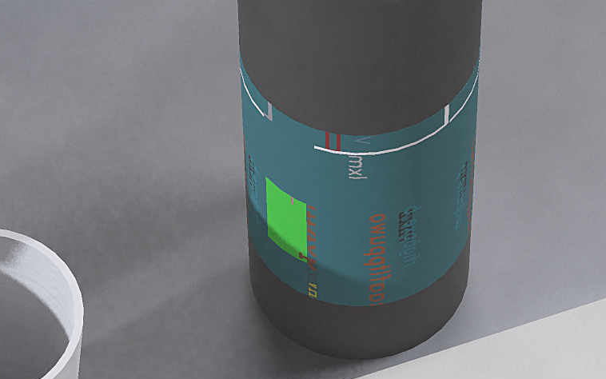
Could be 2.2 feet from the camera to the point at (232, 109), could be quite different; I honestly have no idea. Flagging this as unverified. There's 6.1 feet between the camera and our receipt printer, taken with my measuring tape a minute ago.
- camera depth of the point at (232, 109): 4.9 feet
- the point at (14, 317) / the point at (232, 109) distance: 0.6 feet
